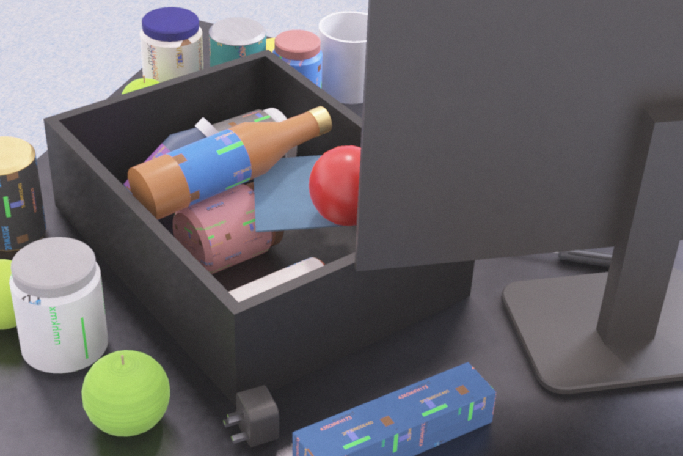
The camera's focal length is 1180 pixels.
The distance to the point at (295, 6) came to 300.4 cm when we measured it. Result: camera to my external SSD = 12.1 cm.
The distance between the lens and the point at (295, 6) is 300.4 cm.
